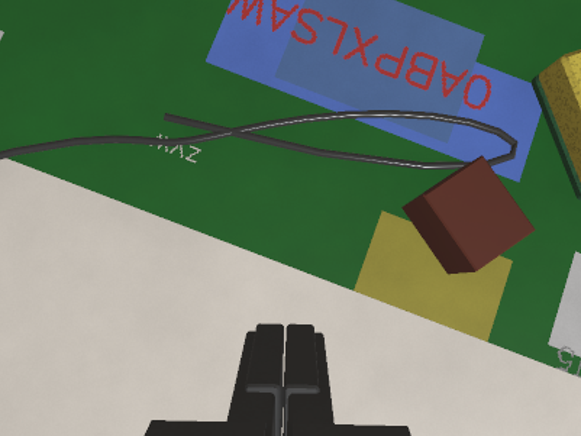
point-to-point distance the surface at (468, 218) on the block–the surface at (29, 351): 193 millimetres.
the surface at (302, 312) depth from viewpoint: 237 millimetres.
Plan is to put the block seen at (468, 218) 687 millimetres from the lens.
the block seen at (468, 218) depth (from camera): 213 millimetres.
